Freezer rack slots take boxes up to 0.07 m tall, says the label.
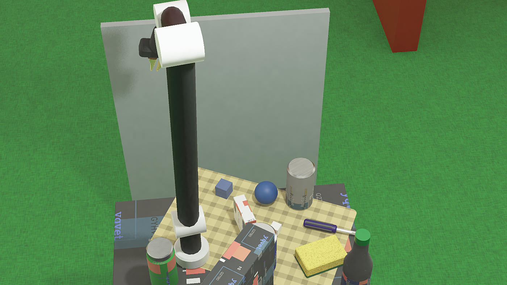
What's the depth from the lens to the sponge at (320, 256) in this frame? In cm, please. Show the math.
Real span ≈ 7.2 cm
Edge pixels: (315, 241), (326, 271)
Apparent span = √((326 − 315)² + (271 − 241)²) = 32 px
Focal length ≈ 750 px
Distance from the camera = focal length × real span / apparent span = 750 × 7.2 / 32 = 168.8 cm
